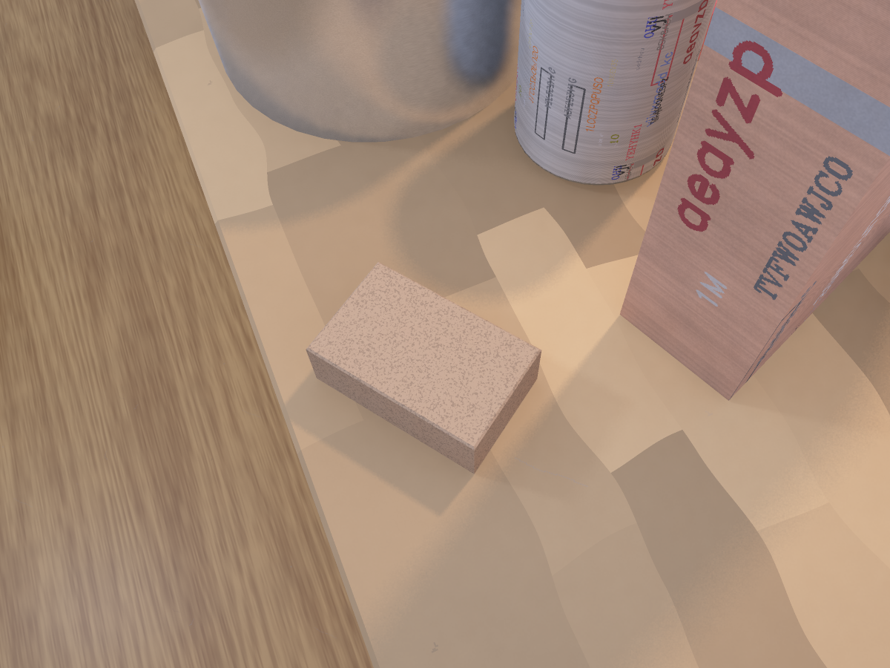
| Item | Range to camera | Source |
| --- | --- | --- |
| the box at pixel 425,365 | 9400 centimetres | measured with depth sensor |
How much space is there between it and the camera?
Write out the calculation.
9400 centimetres can't be right, so I'll go by the picture.
Real size ≈ 5.1 cm
Edges: (387, 420), (457, 304)
Size in the image = sqrt((457 - 387)^2 + (420 - 304)^2) = 135 px
Focal length ≈ 810 px
Depth = focal length * real size / size in the image = 810 * 5.1 / 135 = 30.6 cm
